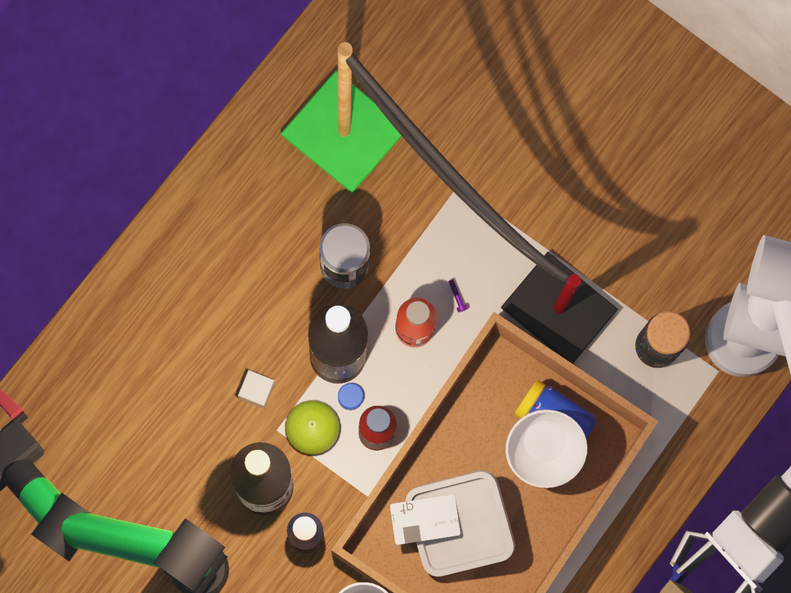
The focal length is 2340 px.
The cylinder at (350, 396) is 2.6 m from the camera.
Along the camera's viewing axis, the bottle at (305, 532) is 2.5 m out.
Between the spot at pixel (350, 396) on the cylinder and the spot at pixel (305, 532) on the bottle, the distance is 0.2 m.
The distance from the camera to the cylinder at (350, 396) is 2.6 m.
